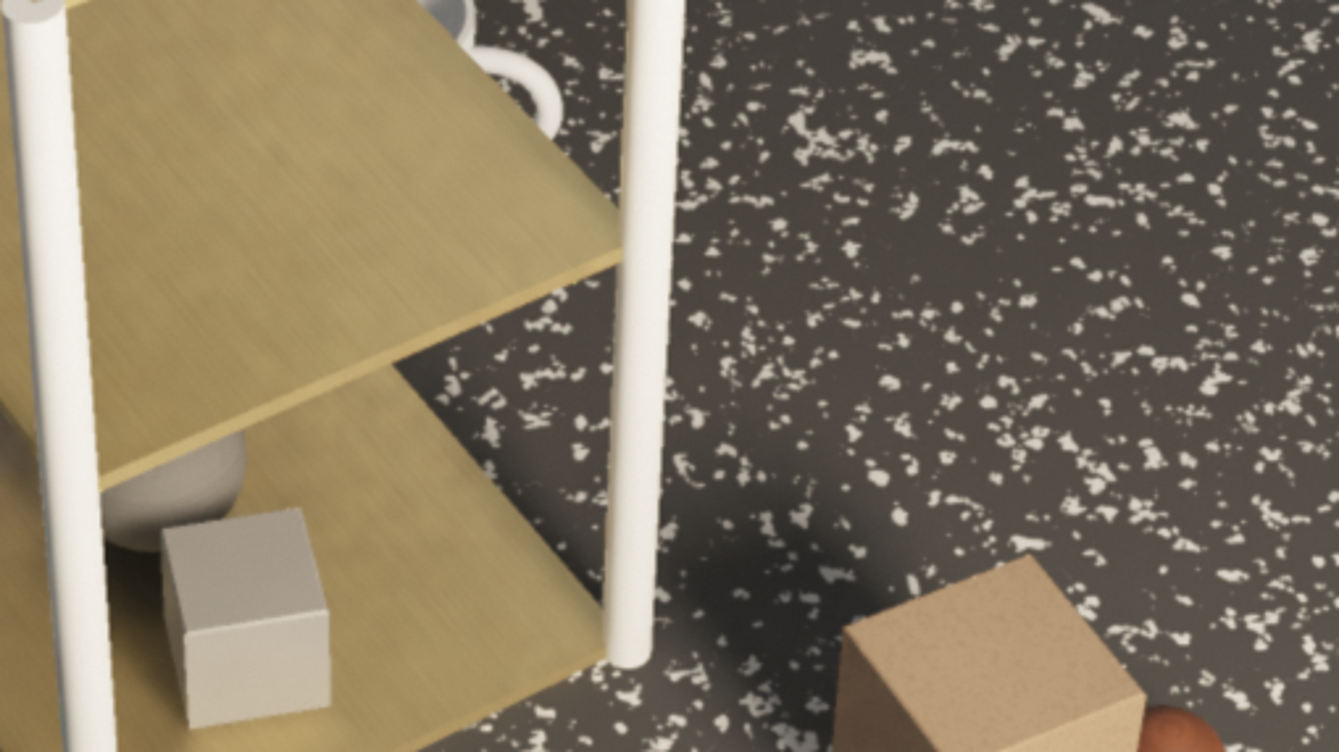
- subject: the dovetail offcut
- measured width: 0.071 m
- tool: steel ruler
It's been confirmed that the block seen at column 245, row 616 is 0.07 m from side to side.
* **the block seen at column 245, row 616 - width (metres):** 0.07
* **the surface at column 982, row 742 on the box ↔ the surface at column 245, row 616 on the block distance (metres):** 0.33
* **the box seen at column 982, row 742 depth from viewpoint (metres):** 1.71
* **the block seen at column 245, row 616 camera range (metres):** 1.83
